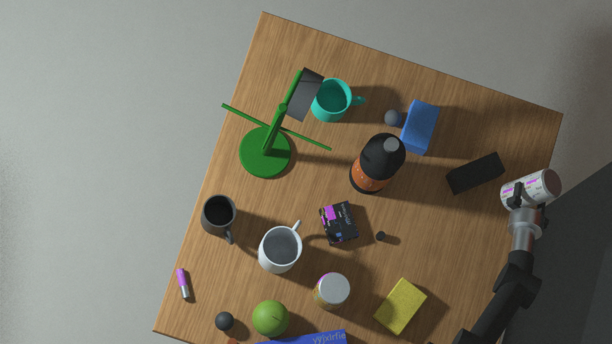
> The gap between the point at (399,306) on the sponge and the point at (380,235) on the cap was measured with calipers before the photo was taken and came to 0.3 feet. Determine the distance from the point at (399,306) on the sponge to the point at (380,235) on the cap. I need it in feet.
0.3 feet
